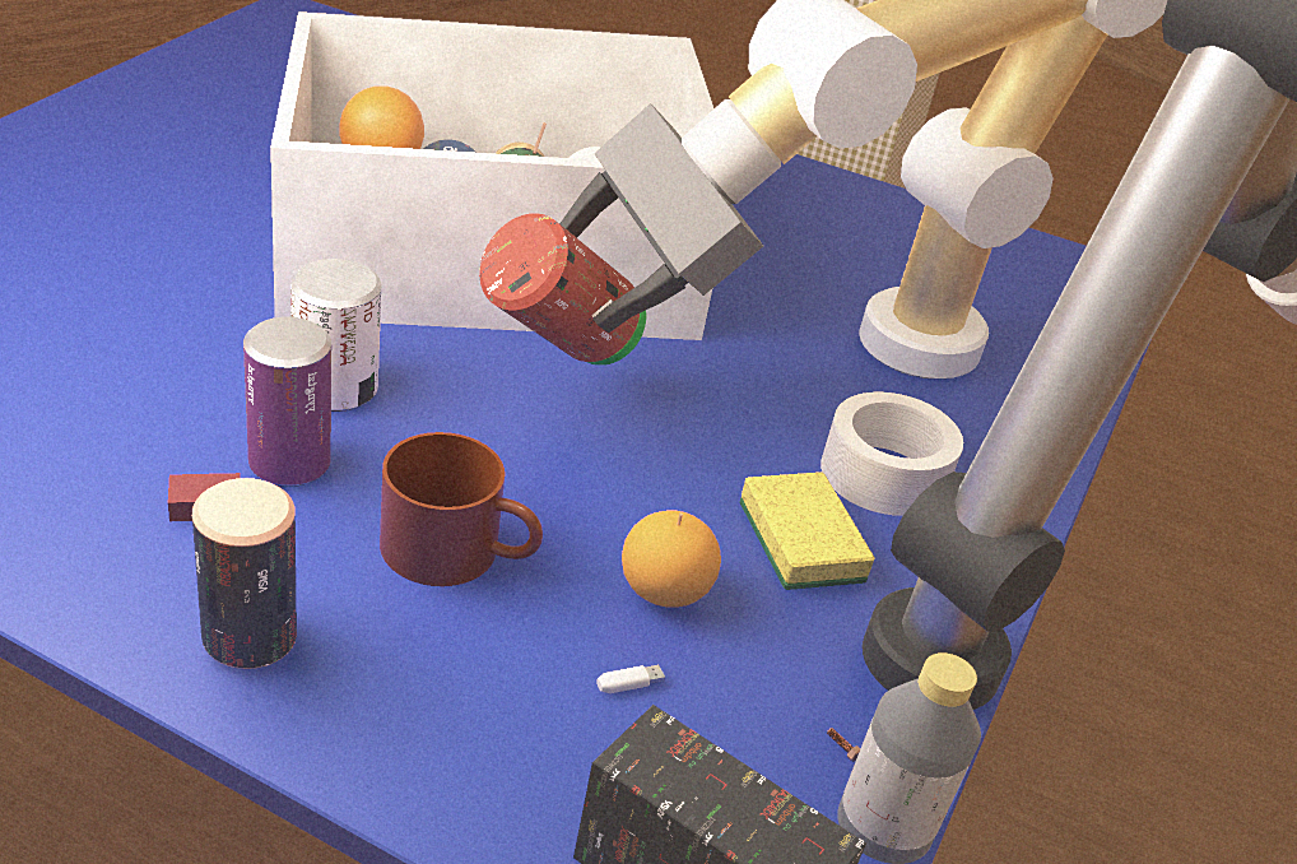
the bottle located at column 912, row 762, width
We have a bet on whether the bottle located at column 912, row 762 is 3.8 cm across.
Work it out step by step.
Depth ≈ 83.2 cm
Endpoints: (867, 736), (962, 777)
Size in pixels = sqrt((962 - 867)^2 + (777 - 736)^2) = 103 px
Focal length ≈ 1400 px
Real size = depth * size in pixels / focal length = 83.2 * 103 / 1400 = 6.1 cm
